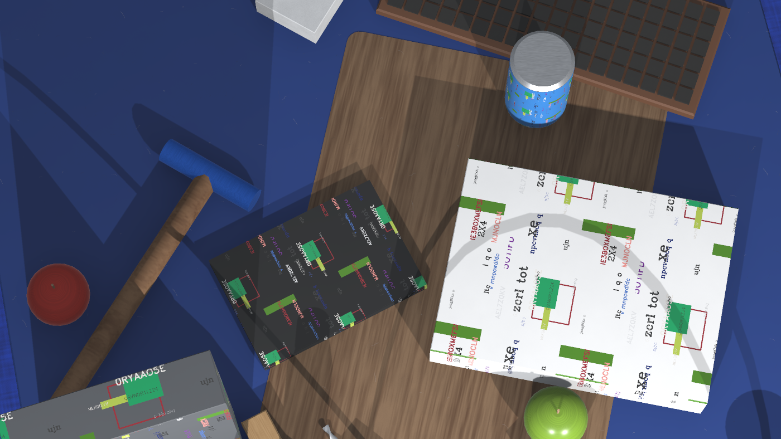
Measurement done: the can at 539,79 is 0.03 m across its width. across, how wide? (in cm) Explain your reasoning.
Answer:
True span ≈ 3.0 cm (as stated)
There's nothing to calculate: the width is 3.0 cm.
